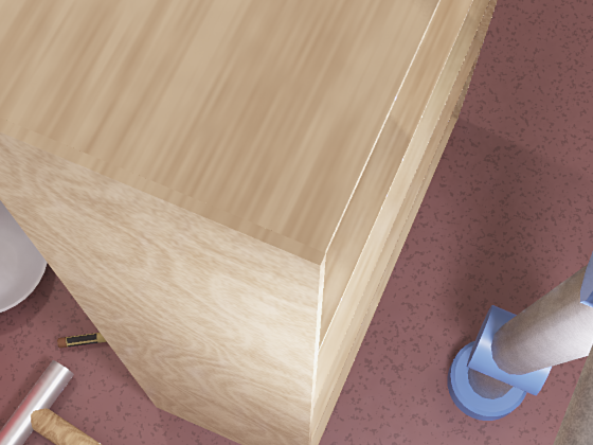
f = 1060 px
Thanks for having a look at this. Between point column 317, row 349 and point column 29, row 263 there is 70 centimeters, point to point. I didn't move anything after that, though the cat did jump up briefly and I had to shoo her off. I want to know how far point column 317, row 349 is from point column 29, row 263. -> 70 centimeters
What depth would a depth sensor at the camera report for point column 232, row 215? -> 43 centimeters
